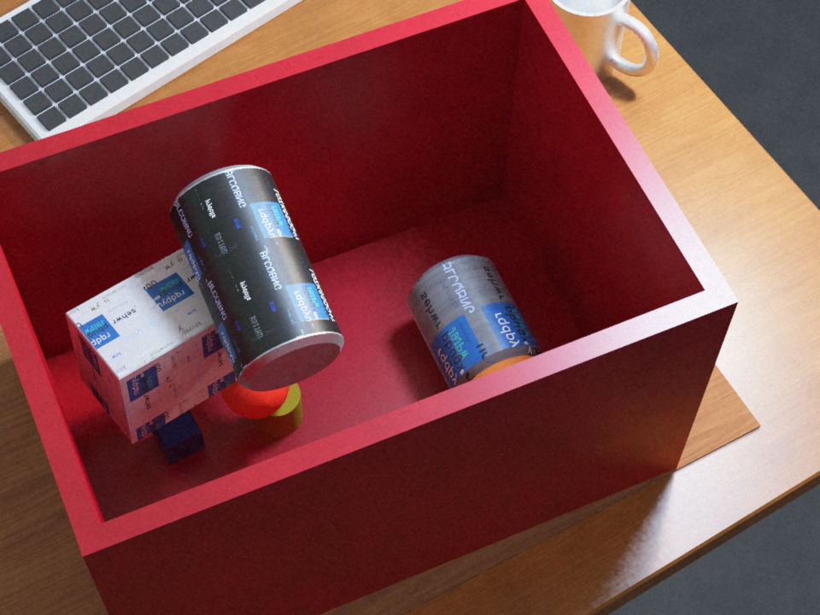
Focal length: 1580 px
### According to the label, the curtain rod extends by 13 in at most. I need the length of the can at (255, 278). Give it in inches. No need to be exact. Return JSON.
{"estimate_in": 5}

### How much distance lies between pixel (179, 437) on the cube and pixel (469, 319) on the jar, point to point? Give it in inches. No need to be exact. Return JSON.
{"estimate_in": 8}

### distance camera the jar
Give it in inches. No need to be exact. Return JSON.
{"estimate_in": 41}

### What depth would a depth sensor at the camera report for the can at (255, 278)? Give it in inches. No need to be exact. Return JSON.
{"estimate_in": 35}

